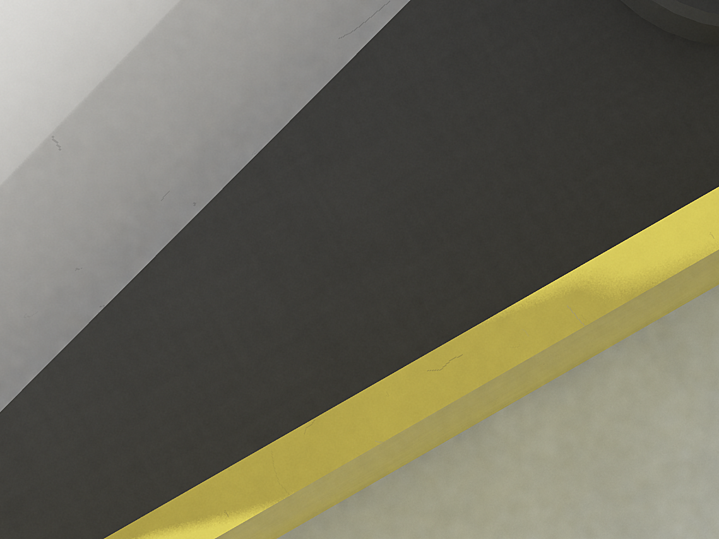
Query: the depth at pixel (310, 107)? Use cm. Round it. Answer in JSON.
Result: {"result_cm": 71}
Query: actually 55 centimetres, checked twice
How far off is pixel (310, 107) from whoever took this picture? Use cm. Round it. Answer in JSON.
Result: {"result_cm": 55}
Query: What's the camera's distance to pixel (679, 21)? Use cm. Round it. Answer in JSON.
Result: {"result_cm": 53}
